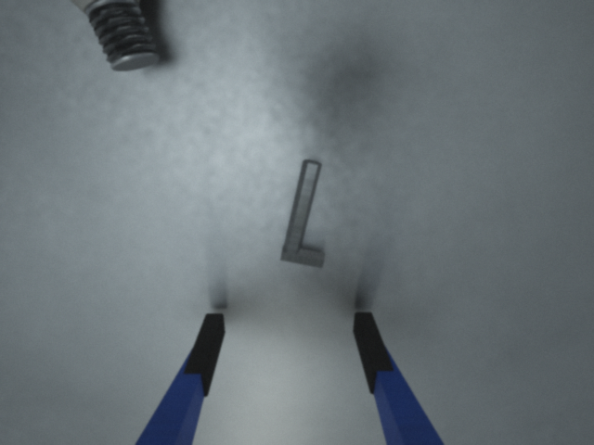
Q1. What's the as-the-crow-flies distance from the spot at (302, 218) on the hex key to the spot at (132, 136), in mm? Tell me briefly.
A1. I get 68 millimeters.

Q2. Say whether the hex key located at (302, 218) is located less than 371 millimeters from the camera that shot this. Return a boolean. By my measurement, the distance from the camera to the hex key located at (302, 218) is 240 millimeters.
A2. true

